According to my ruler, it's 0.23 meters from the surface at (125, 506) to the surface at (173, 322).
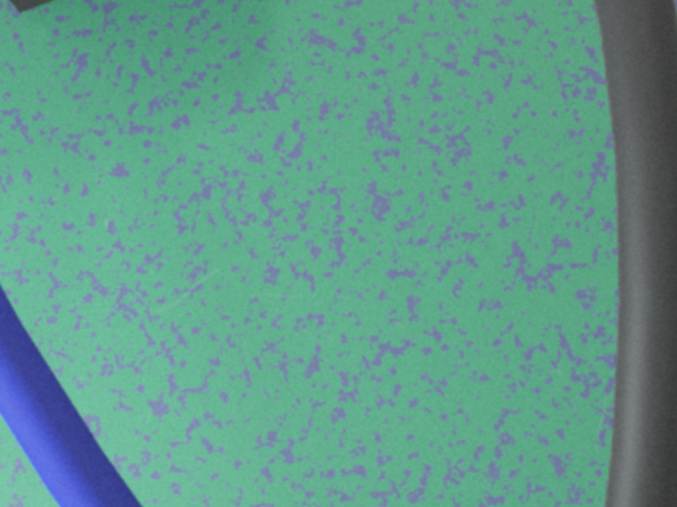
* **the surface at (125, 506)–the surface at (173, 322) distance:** 0.23 meters.
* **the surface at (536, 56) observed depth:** 0.44 meters.
